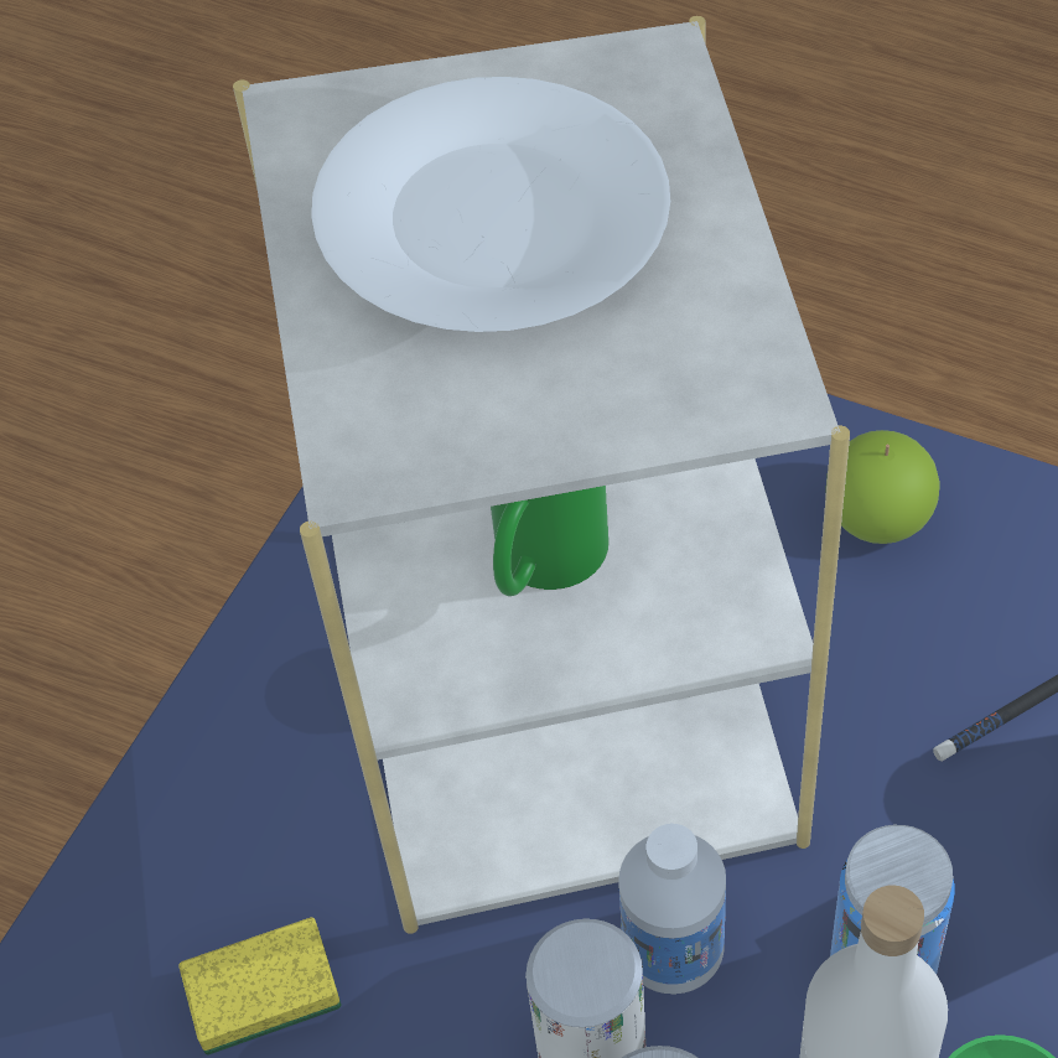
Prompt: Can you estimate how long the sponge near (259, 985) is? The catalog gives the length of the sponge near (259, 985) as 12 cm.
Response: 12 cm.

